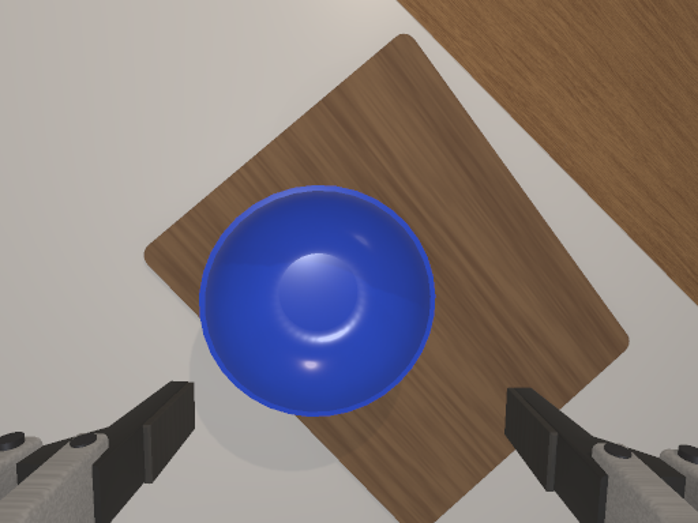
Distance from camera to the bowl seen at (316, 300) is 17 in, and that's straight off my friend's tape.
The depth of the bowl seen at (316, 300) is 17 in.
